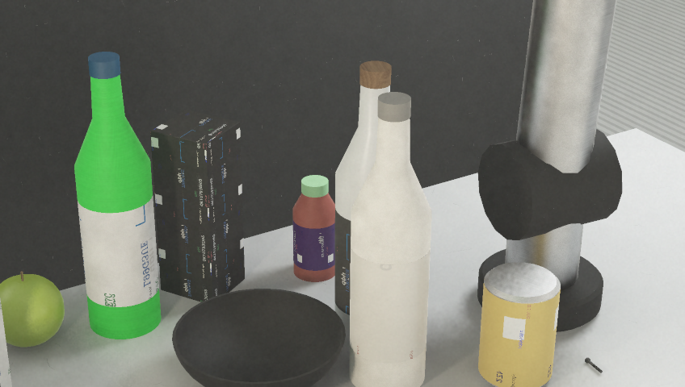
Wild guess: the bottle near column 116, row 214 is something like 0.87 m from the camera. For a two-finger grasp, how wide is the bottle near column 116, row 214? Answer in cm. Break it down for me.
Distance from the camera ≈ 128.1 cm
Endpoints: (78, 198), (152, 192)
Size in the image = √((152 − 78)² + (198 − 192)²) = 74 px
Focal length ≈ 1270 px
Actual size = distance from the camera × size in the image ÷ focal length = 128.1 × 74 ÷ 1270 = 7.5 cm
